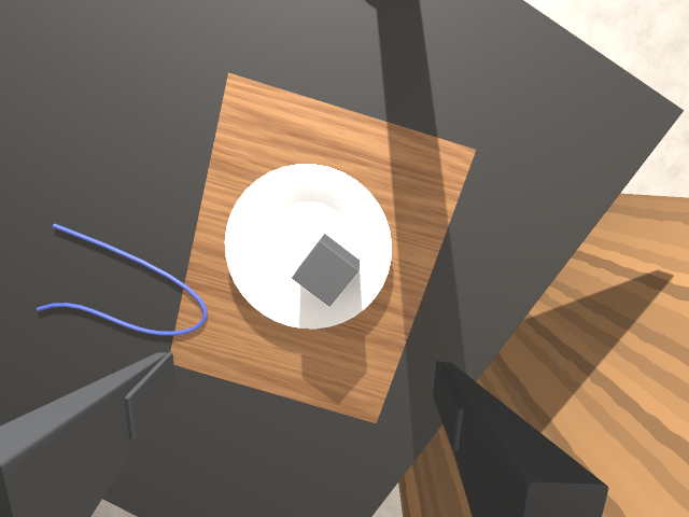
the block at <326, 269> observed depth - 408mm
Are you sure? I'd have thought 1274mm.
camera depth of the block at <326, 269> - 408mm
